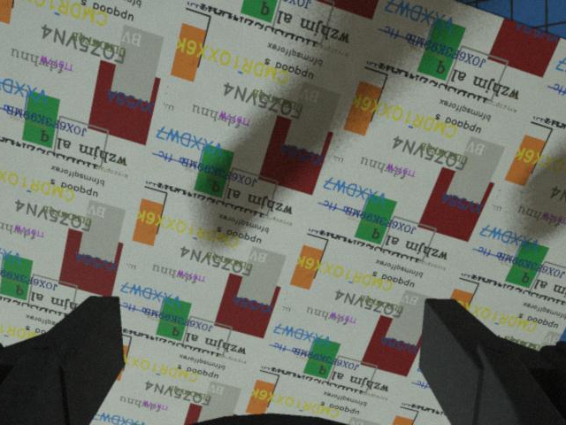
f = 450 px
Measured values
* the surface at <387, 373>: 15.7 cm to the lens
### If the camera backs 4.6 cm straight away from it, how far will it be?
Going by the figure you gave, it's 20.3 cm.

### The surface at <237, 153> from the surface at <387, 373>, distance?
It comes to 9.2 cm.

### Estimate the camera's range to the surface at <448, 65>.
12.9 cm from the camera.

